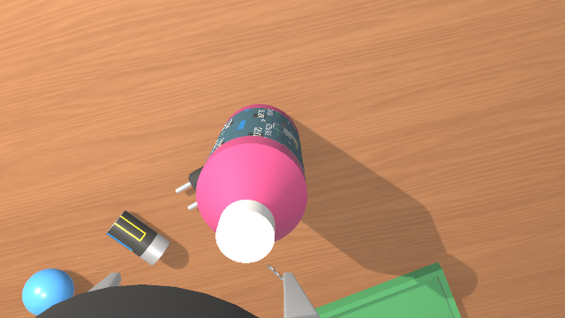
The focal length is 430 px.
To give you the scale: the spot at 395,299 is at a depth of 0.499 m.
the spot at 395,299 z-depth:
0.499 m.
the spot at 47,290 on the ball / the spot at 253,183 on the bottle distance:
0.305 m.
